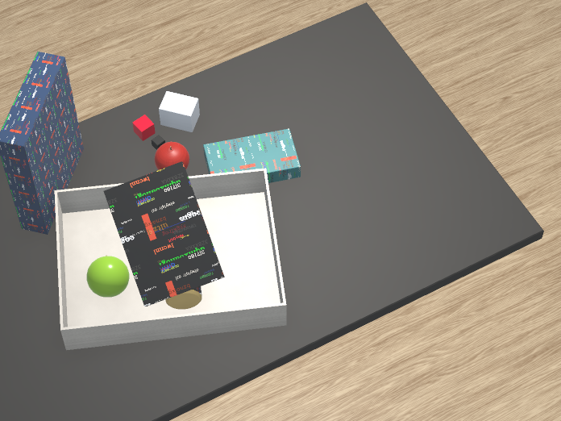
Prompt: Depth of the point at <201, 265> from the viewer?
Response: Roughly 2.44 m.

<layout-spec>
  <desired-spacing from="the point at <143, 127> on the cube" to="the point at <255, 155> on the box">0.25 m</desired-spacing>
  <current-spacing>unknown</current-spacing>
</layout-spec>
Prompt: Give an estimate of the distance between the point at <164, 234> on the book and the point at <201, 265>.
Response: Roughly 0.09 m.

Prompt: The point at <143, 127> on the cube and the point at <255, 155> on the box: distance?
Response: Roughly 0.23 m.

